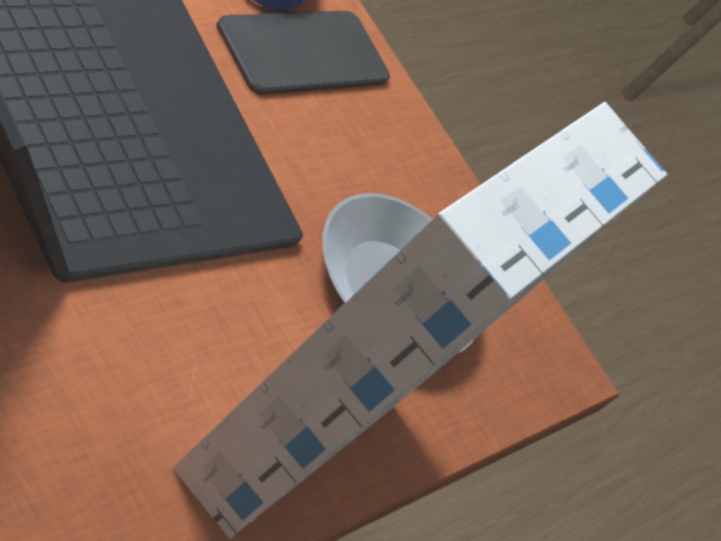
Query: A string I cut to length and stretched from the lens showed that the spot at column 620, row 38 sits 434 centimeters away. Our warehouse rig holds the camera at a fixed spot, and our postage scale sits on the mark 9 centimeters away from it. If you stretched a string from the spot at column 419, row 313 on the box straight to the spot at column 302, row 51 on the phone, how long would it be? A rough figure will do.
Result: 65 centimeters
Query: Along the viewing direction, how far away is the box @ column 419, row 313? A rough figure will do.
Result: 117 centimeters
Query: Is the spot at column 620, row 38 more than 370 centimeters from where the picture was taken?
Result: yes
